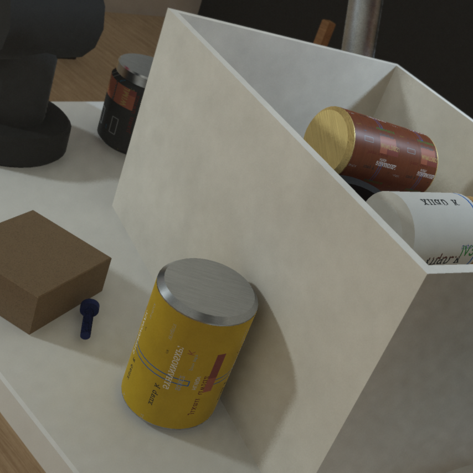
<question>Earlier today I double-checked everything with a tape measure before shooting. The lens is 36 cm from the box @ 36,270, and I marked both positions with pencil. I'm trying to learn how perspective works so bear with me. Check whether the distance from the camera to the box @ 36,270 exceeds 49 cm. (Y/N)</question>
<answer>N</answer>
